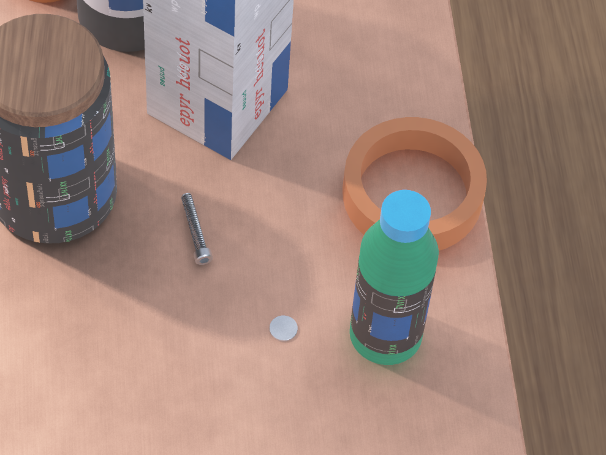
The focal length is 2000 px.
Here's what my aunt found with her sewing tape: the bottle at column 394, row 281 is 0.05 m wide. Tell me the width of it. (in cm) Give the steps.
Real span ≈ 5.0 cm (your figure)
Answer: 5.0 cm
